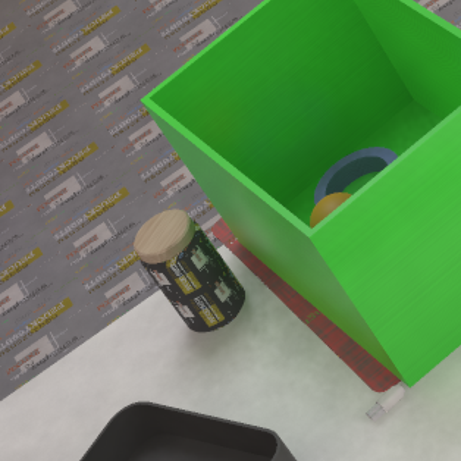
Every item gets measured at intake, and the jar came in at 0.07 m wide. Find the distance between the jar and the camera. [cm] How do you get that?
Real span ≈ 7.0 cm (as stated)
Edges: (161, 291), (216, 251)
Apparent span = sqrt((216 - 161)^2 + (291 - 251)^2) = 68 px
Focal length ≈ 2540 px
Distance = focal length * real span / apparent span = 2540 * 7.0 / 68 = 261.5 cm
